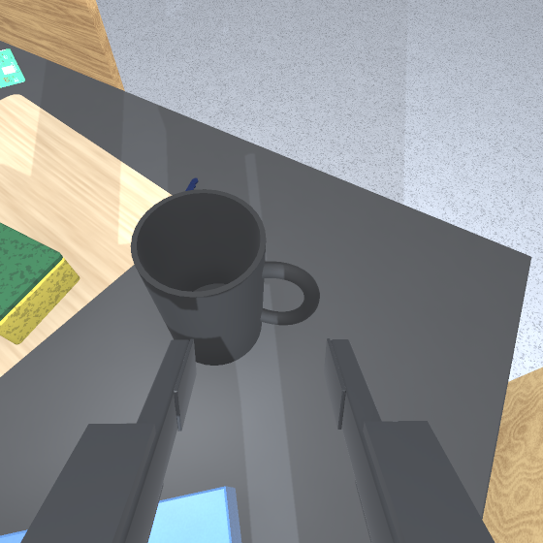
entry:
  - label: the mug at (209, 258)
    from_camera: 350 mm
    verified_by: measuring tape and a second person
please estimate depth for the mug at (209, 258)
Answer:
No need to estimate: it's 350 mm.
